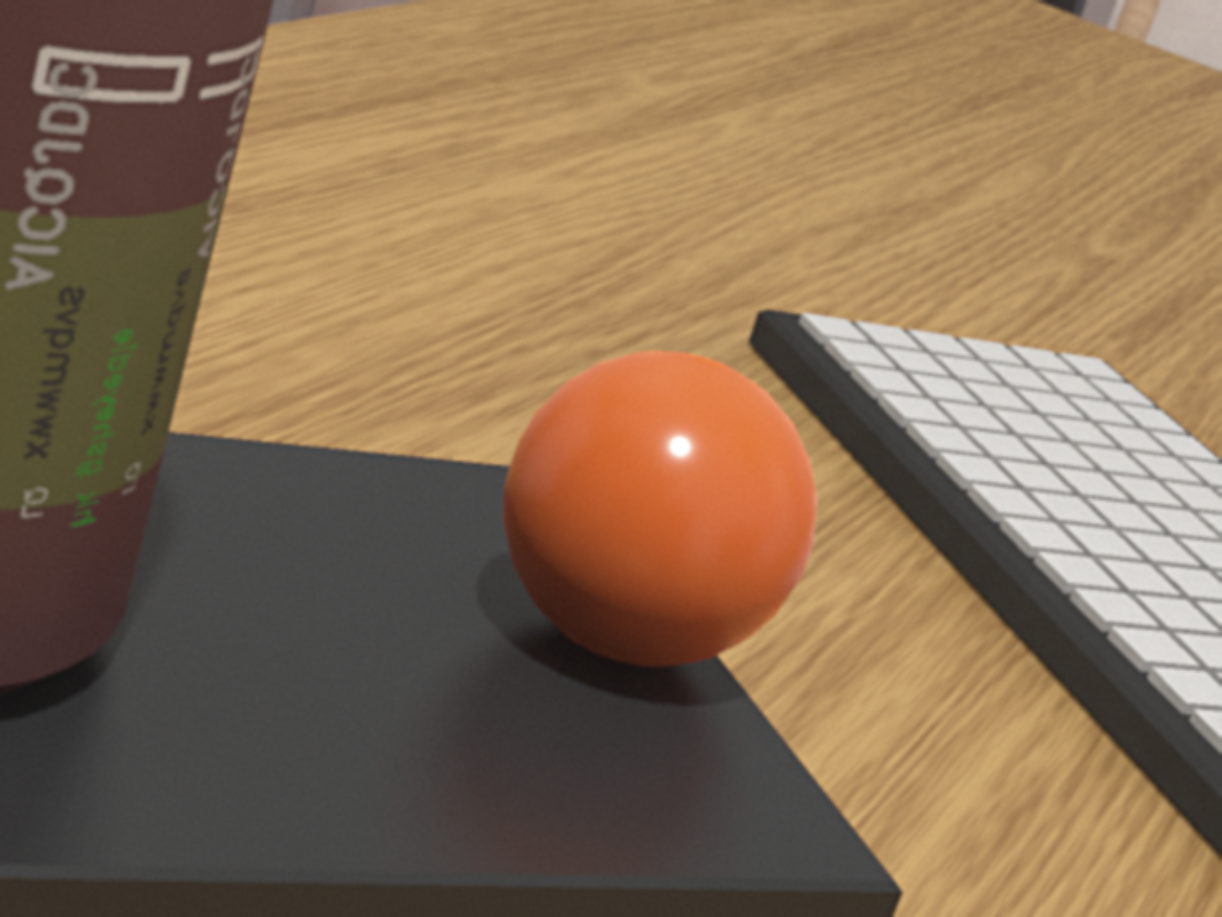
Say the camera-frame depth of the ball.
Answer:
32.6 cm.
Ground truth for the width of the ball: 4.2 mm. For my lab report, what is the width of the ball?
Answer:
It looks closer to 4.2 cm, so I'd double-check that 4.2 mm.
